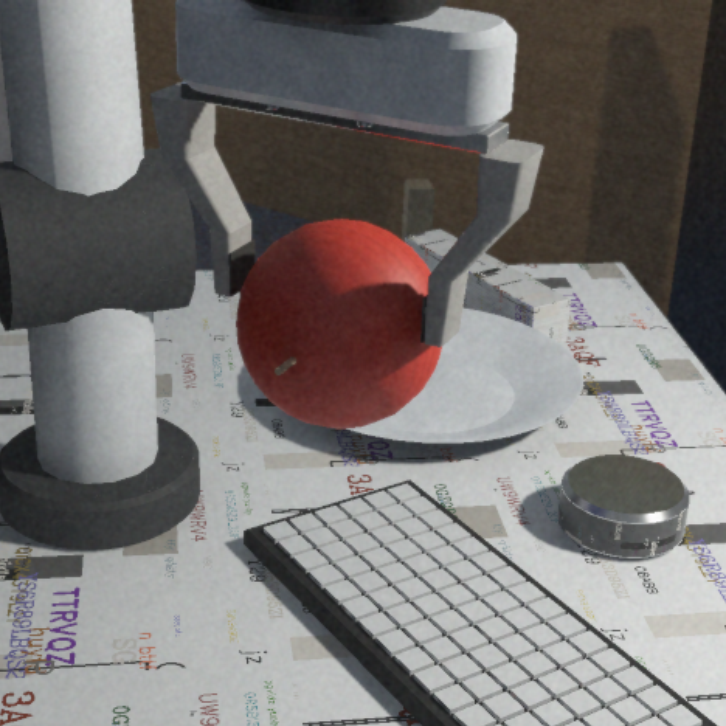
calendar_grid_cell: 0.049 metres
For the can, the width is 0.08 metres.
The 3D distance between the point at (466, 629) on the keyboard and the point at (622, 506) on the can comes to 0.16 metres.
